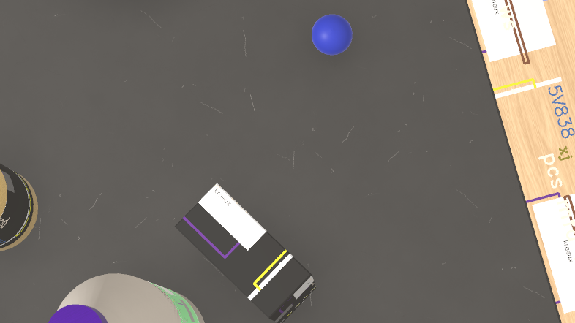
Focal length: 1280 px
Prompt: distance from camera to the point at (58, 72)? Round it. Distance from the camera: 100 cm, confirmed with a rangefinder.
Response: 100 cm

